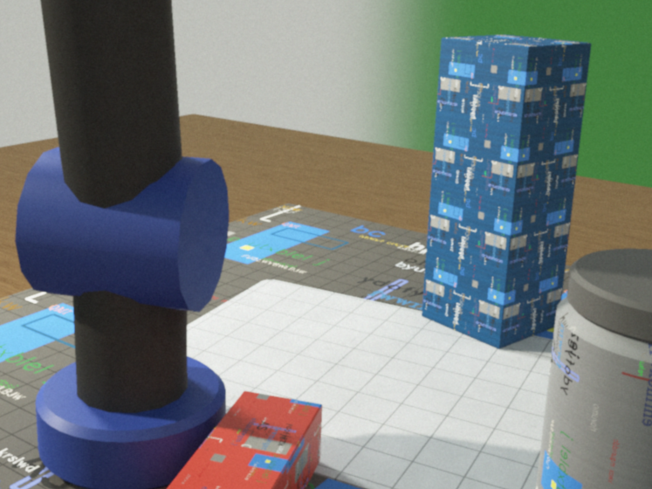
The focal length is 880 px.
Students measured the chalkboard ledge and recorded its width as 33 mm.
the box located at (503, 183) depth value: 594 mm
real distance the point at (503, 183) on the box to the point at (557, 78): 79 mm
